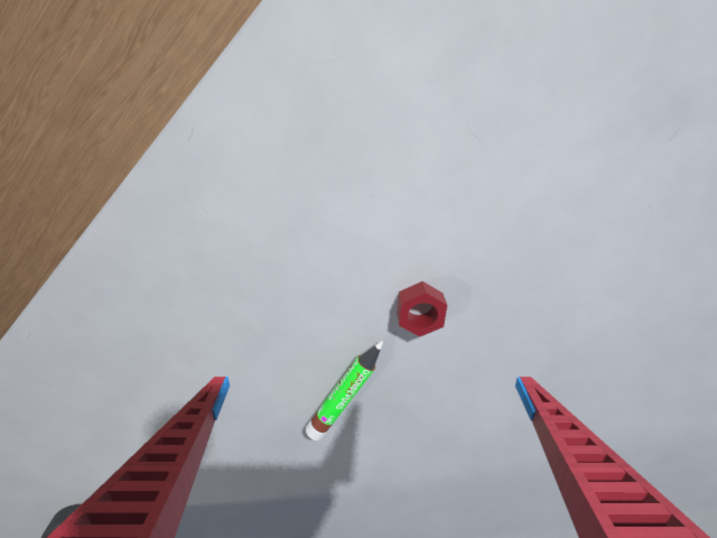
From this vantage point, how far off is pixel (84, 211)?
124 cm
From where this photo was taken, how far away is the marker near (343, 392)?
33 cm
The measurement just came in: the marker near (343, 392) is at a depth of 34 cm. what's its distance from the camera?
34 cm
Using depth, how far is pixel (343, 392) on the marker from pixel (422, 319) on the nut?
8.8 cm
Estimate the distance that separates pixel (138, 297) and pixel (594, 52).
34 cm
